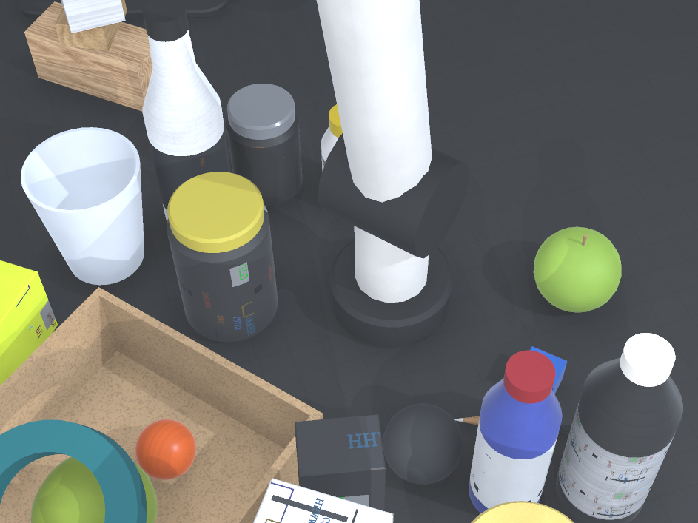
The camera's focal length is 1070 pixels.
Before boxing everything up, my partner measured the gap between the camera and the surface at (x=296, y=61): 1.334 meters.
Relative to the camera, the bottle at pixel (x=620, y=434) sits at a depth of 0.824 meters.
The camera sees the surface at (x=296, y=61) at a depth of 1.334 meters.
